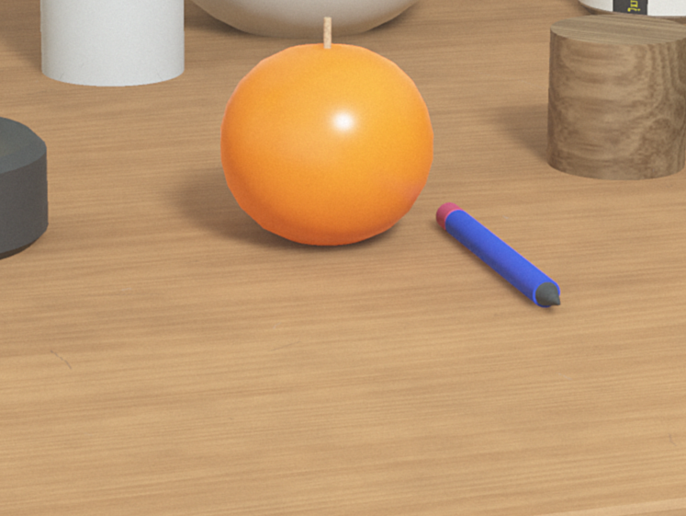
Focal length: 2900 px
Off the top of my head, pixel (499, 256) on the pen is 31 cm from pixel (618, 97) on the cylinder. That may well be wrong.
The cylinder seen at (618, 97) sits 106.1 cm from the camera.
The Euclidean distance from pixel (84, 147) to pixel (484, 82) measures 19.4 cm.
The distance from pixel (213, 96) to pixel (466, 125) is 11.1 cm.
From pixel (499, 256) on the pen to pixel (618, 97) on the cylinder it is 13.5 cm.
